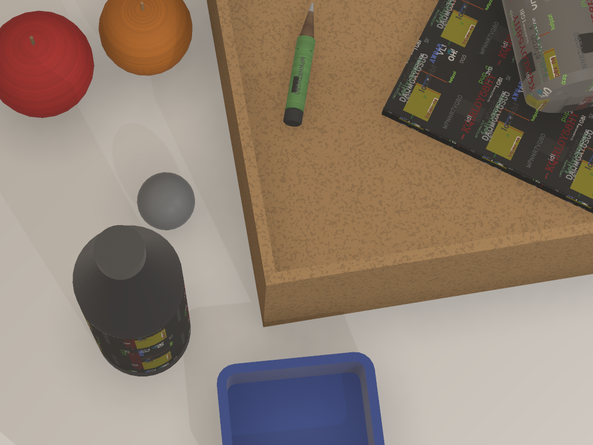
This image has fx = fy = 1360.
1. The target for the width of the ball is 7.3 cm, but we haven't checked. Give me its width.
About 4.2 cm.
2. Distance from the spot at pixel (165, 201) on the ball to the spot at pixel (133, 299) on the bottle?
~16.8 cm
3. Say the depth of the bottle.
82.6 cm.
